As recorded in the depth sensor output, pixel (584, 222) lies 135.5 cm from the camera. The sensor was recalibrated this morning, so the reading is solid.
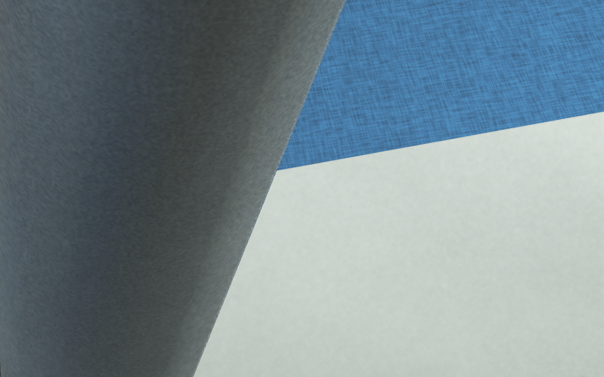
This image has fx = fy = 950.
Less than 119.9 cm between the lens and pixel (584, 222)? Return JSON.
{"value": false}
